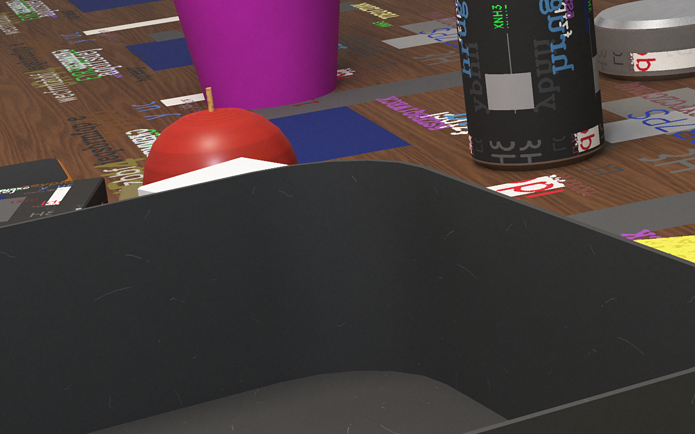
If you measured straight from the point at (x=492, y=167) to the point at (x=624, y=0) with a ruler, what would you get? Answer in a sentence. Going straight from the point at (x=492, y=167) to the point at (x=624, y=0) covers 485 mm.
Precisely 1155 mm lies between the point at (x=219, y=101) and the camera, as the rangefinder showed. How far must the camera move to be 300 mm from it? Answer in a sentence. That comes to 855 mm.
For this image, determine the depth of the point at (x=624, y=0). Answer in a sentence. The point at (x=624, y=0) sits 1370 mm from the camera.
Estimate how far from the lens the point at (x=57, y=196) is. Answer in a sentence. Along the camera's viewing axis, the point at (x=57, y=196) is 813 mm out.
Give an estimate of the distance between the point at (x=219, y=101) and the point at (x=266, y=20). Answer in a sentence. The vector from the point at (x=219, y=101) to the point at (x=266, y=20) has a length of 63 mm.
